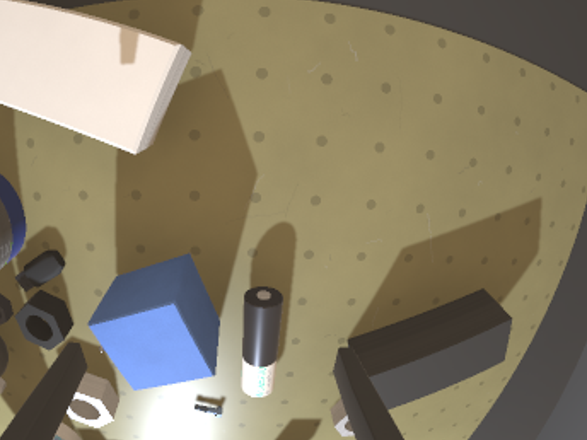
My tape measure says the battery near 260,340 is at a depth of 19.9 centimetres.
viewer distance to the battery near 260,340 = 19.9 centimetres
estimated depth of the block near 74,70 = 12.1 centimetres
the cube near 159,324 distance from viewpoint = 15.2 centimetres
